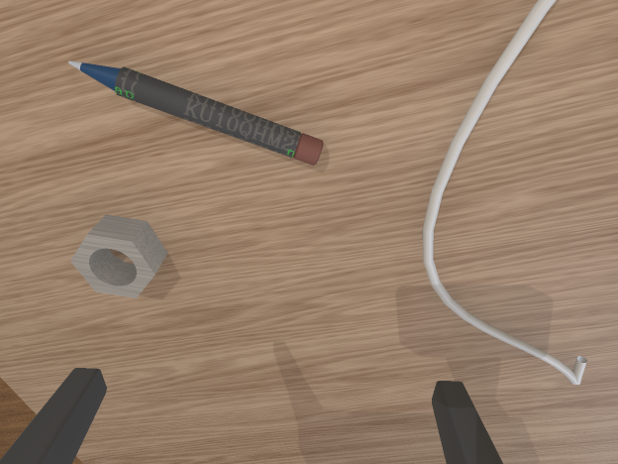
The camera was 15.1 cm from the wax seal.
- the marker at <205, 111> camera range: 17.7 cm.
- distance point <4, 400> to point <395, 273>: 173.7 cm.
